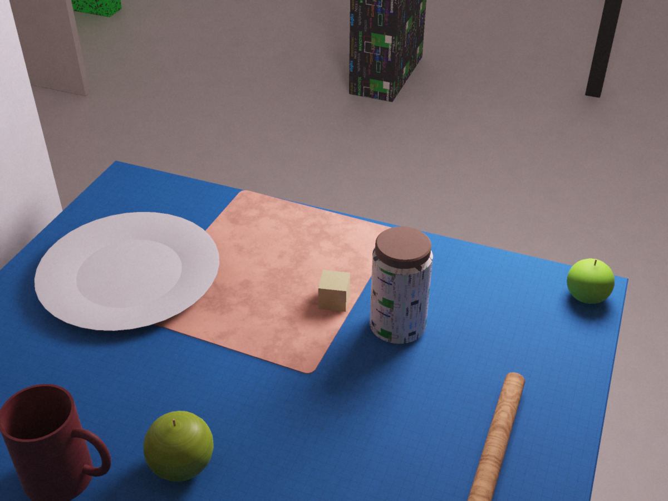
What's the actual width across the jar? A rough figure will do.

About 0.07 meters across.

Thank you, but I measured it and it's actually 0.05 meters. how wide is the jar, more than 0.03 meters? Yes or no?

yes

